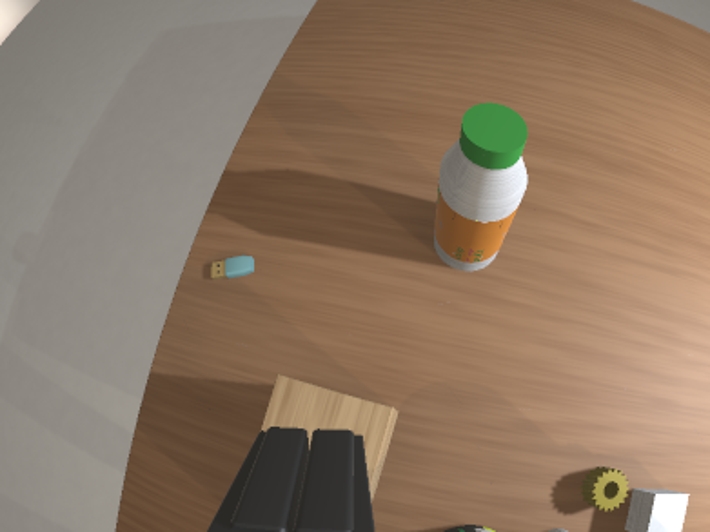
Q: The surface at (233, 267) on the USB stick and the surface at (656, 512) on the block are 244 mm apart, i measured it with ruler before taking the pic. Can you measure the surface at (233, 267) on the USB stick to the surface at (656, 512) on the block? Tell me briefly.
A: The stated value is 244 mm.
